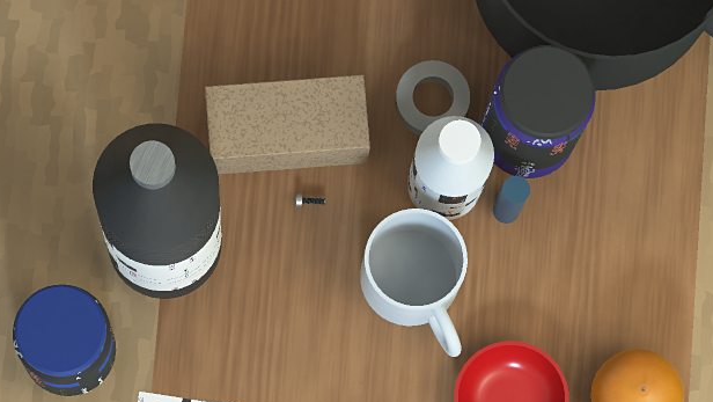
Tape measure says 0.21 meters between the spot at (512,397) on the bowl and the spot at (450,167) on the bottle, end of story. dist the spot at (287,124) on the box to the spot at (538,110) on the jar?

approximately 0.2 meters

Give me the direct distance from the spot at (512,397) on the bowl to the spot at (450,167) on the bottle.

0.21 meters

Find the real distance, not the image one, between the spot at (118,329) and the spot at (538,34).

approximately 0.39 meters

